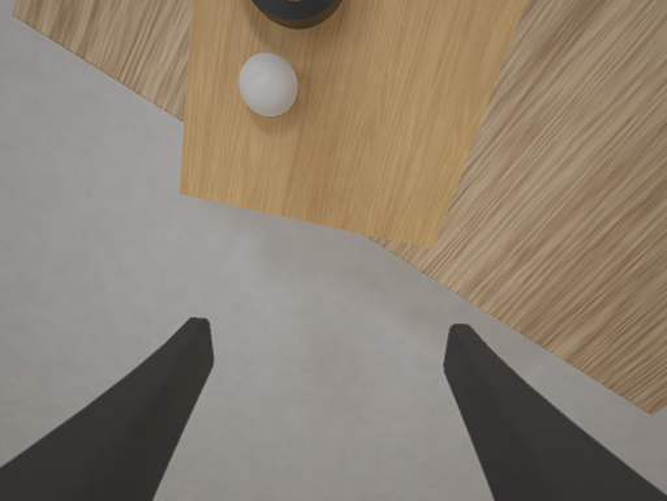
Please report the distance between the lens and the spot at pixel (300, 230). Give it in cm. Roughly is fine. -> 120
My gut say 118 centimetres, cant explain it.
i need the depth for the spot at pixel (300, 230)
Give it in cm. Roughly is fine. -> 120
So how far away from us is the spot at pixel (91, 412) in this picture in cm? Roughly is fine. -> 7
